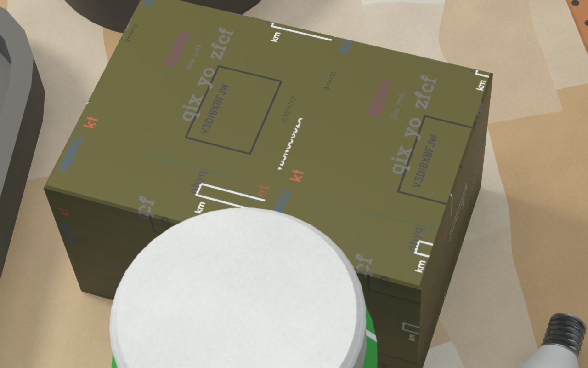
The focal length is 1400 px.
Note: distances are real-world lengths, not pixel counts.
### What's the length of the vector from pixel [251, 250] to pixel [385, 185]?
~10 cm

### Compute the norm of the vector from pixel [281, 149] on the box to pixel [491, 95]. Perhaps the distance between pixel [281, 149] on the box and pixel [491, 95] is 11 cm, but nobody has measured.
~11.6 cm

